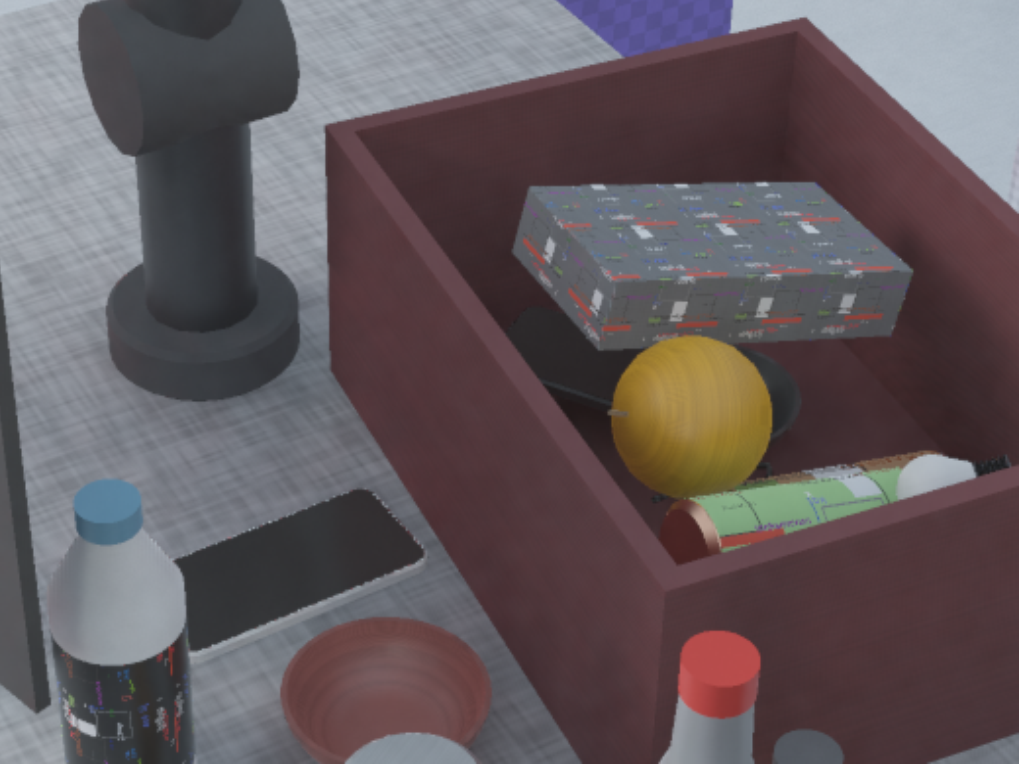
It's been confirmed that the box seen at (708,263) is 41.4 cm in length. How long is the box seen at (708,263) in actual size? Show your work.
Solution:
Real size ≈ 41.4 cm (your figure)
No estimate is needed, so the answer is 41.4 cm.
